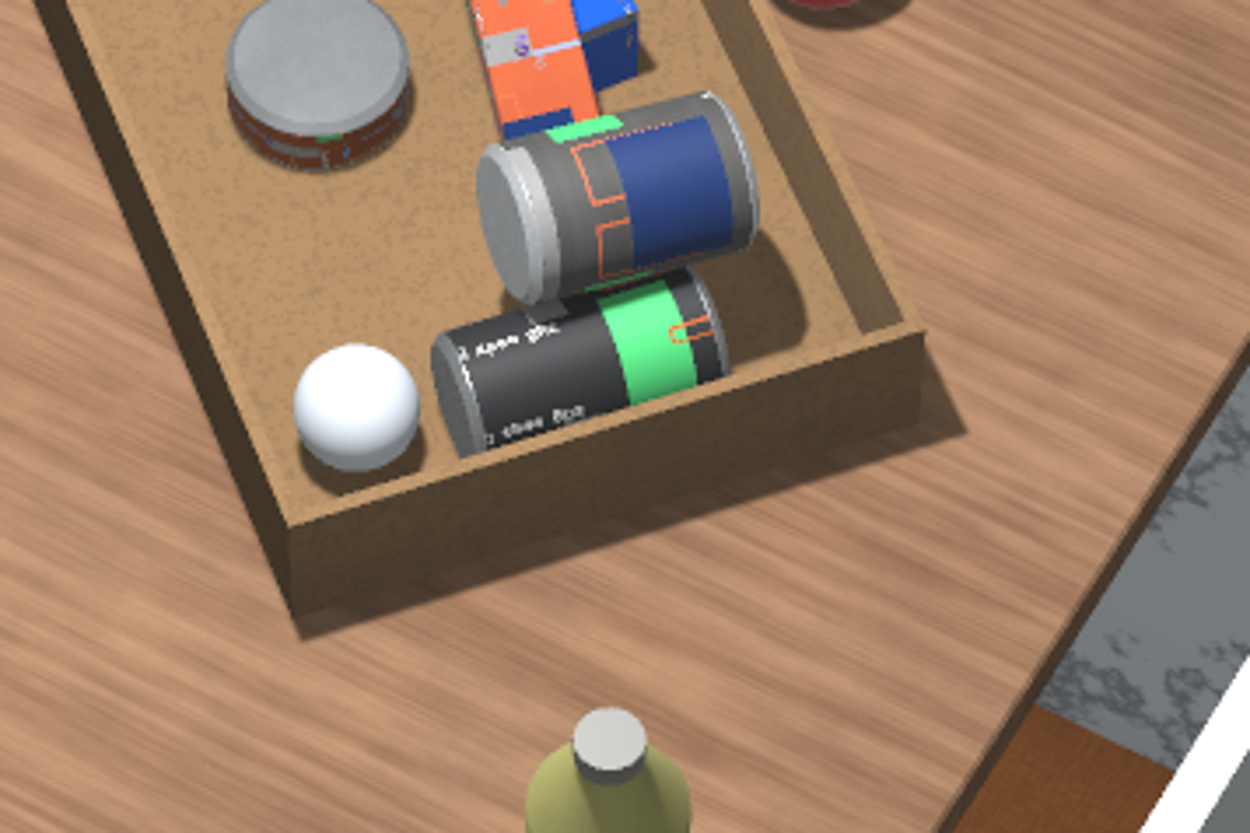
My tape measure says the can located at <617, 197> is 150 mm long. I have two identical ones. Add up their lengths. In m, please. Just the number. 0.3
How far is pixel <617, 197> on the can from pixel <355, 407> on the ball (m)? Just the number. 0.18
